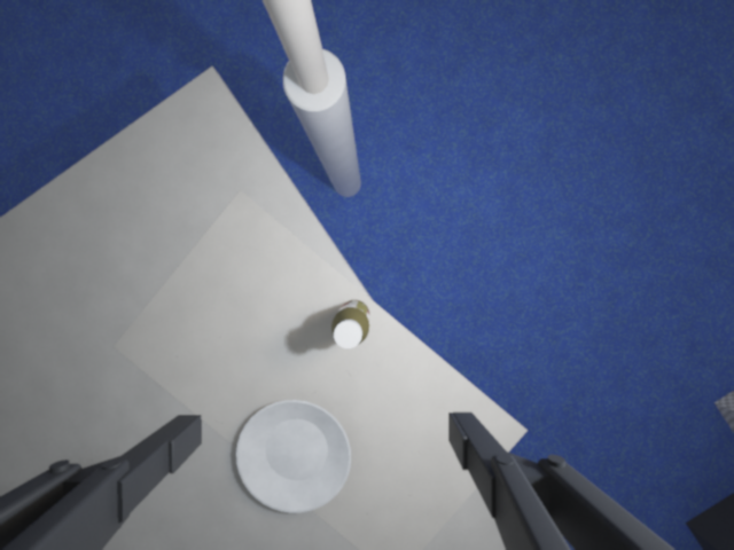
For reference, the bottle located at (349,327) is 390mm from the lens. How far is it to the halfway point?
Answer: 195mm
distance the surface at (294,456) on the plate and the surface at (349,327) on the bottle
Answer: approx. 285mm
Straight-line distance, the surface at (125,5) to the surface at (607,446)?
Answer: approx. 2183mm
